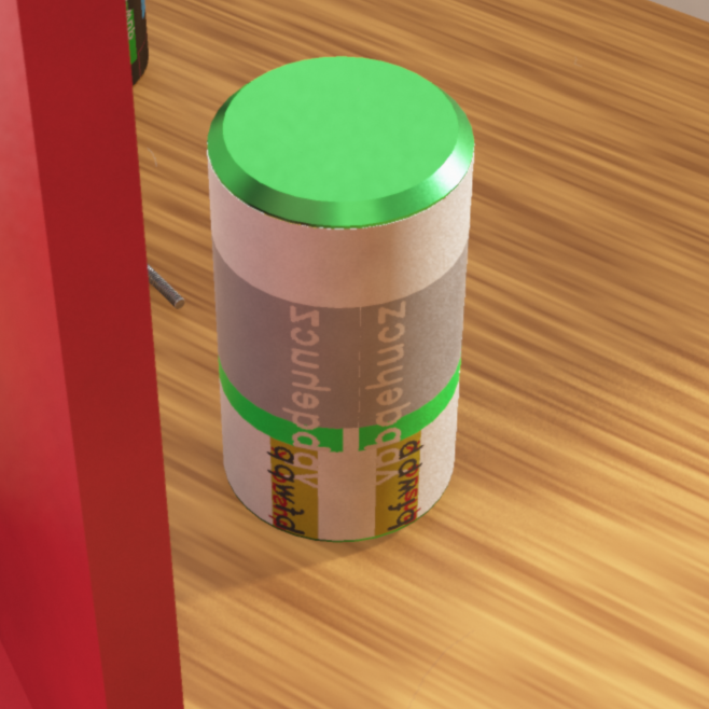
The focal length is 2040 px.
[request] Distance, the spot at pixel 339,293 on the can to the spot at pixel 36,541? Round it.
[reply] Around 4 inches
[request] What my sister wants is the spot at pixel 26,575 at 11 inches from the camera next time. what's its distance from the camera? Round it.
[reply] Around 18 inches
